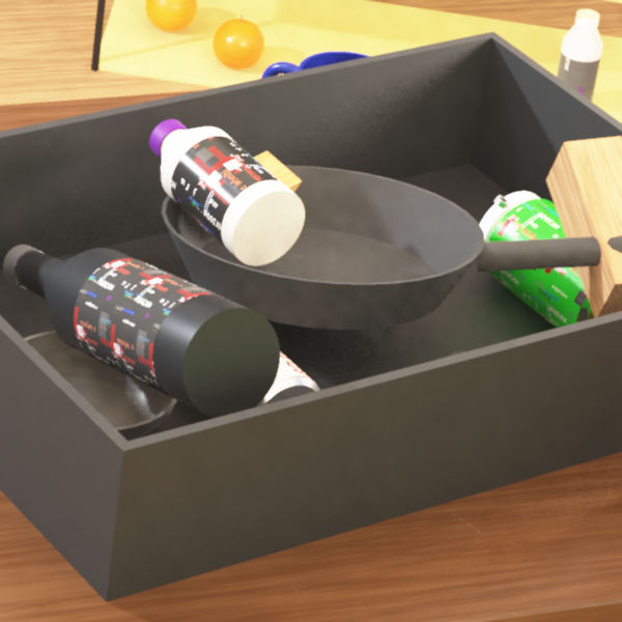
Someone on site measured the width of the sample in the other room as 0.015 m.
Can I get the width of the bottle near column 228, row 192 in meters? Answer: approximately 0.06 m
